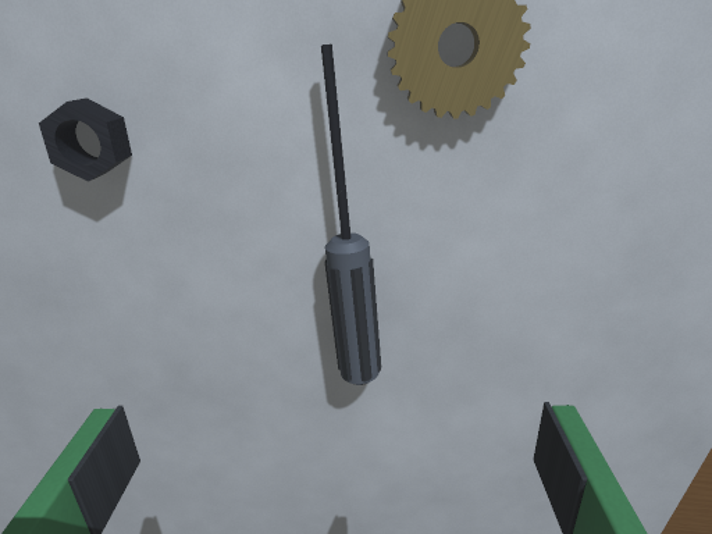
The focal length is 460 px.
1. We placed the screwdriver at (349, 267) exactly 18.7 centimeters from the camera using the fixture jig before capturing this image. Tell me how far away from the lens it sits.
18.7 centimeters
